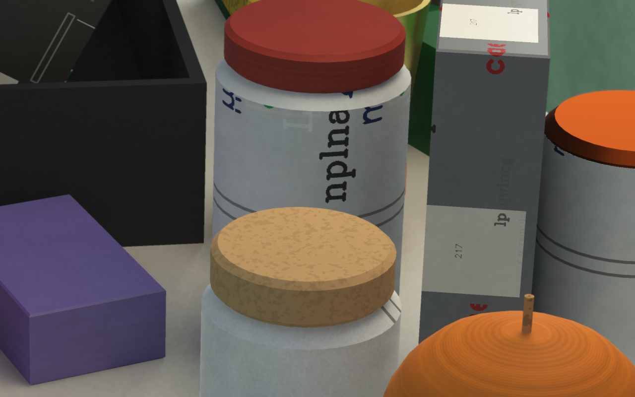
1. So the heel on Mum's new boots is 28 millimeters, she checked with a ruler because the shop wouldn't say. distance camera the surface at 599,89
3087 millimeters
